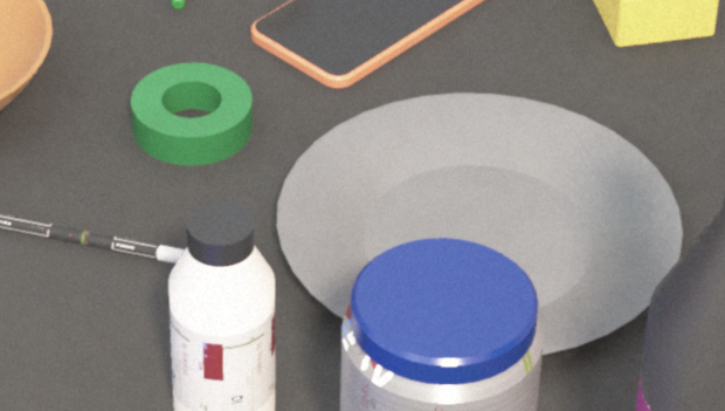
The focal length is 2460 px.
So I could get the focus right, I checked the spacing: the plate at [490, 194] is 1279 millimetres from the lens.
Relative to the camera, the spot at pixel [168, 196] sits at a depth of 1279 millimetres.
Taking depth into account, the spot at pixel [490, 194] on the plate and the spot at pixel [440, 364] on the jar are 293 millimetres apart.
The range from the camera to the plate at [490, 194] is 1279 millimetres.
